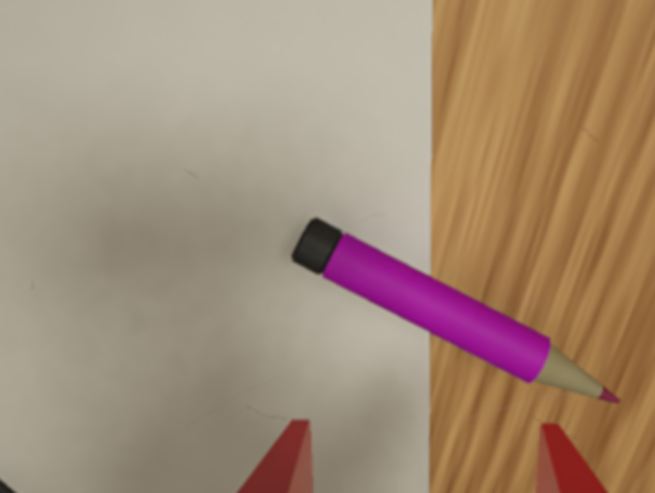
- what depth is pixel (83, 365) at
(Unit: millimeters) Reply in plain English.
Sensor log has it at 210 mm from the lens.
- The camera is separated from pixel (83, 365) by 210 mm.
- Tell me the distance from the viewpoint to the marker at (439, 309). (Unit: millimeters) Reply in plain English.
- The camera is separated from the marker at (439, 309) by 160 mm.
